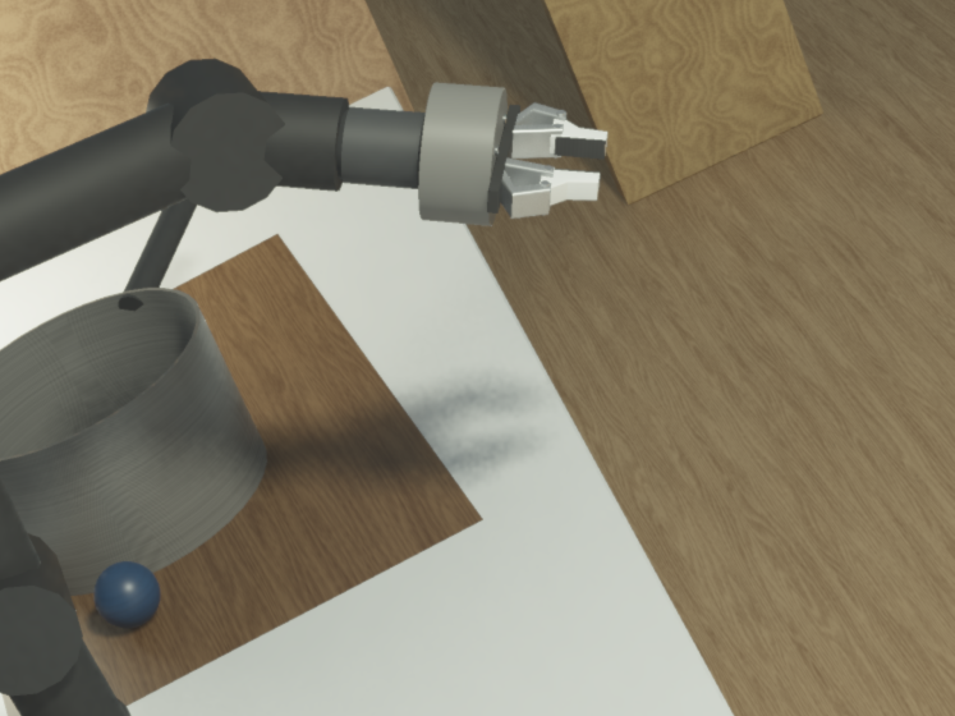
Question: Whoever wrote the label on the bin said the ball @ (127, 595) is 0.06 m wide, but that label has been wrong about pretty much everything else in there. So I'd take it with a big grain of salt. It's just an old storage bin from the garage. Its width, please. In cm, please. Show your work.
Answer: Depth: about 160.5 cm
Edges: (93, 594), (160, 594)
Size in pixels = 160 - 93 = 67 px
Focal length: about 2540 px
Actual size = depth * size in pixels / focal length = 160.5 * 67 / 2540 = 4.2 cm
